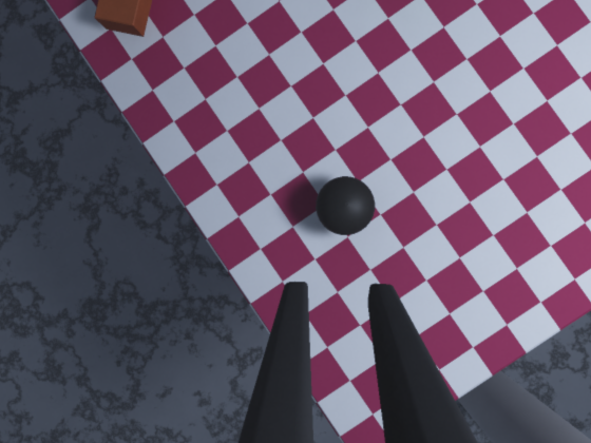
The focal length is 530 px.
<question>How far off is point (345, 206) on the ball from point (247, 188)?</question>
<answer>~8.7 centimetres.</answer>
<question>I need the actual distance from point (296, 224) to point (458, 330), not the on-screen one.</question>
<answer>~14.6 centimetres.</answer>
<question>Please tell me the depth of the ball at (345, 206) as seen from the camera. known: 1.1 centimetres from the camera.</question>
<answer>That 1.1 centimetres doesn't fit this picture. I'd estimate 36 centimetres.</answer>
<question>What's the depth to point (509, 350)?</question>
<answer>~39.4 centimetres.</answer>
